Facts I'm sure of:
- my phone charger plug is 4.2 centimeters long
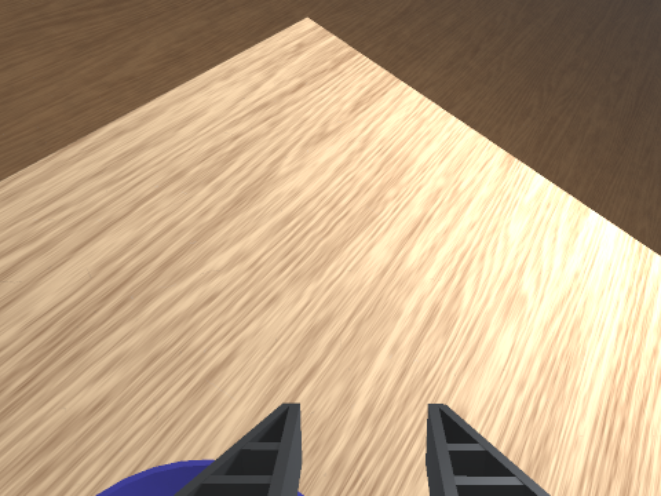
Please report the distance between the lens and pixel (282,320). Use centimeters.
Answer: 41.7 centimeters
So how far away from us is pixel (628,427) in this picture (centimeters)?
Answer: 45.6 centimeters
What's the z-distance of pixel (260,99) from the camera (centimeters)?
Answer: 55.7 centimeters
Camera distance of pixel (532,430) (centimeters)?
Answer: 42.6 centimeters
